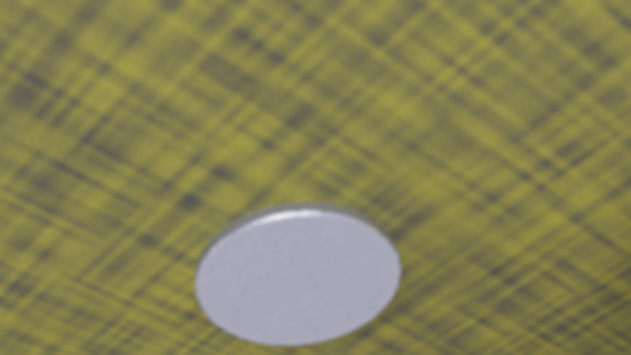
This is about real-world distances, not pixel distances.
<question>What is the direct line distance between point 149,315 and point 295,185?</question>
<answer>0.029 m</answer>
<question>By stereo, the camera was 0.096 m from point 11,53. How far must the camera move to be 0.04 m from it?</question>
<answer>0.056 m</answer>
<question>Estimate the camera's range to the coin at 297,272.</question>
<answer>0.122 m</answer>
